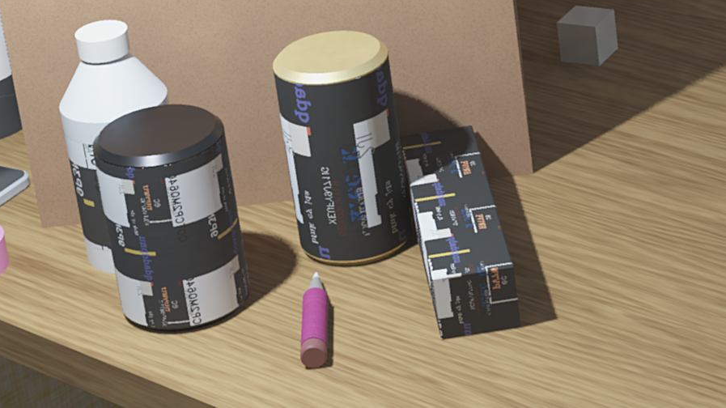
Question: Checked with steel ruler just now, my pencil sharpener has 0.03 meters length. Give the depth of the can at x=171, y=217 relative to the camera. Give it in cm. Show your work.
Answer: True size ≈ 12.7 cm
Opposite edges: (152, 106), (193, 329)
Apparent size = √((193 − 152)² + (329 − 106)²) = 227 px
Focal length ≈ 2960 px
Distance = focal length × true size / apparent size = 2960 × 12.7 / 227 = 165.6 cm
